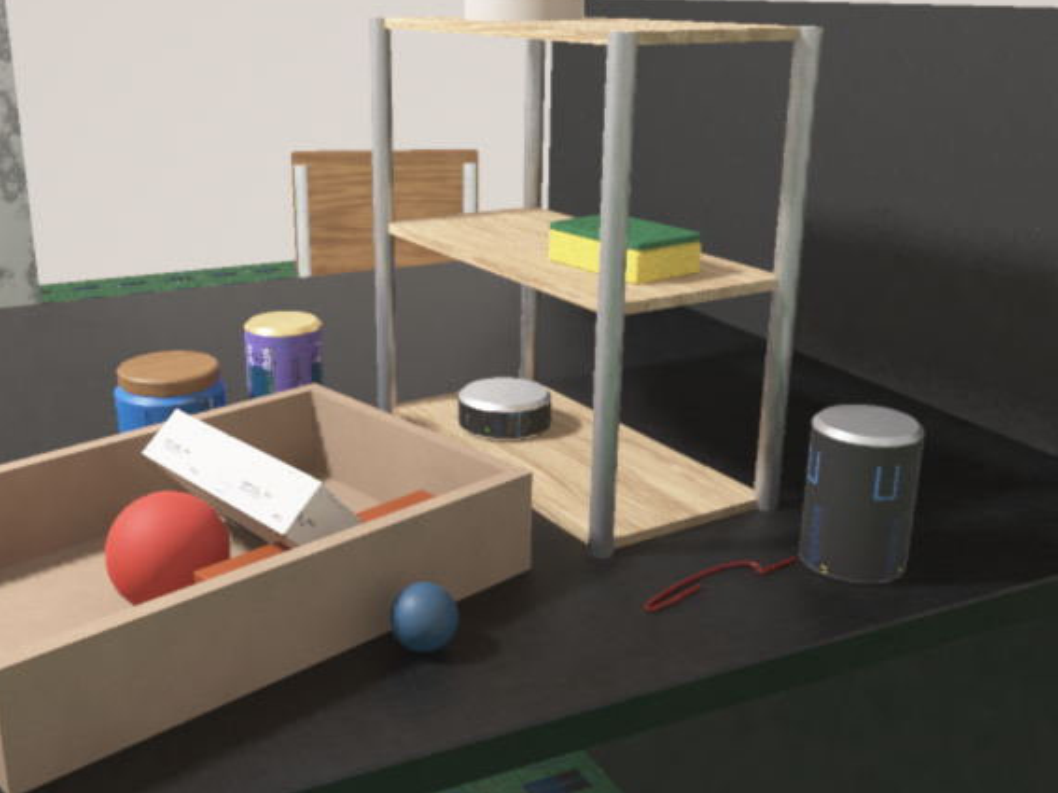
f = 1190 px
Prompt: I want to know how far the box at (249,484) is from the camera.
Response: 30.7 inches

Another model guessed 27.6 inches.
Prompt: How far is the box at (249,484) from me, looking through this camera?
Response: 30.7 inches

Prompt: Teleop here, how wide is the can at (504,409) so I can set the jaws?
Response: 3.2 inches

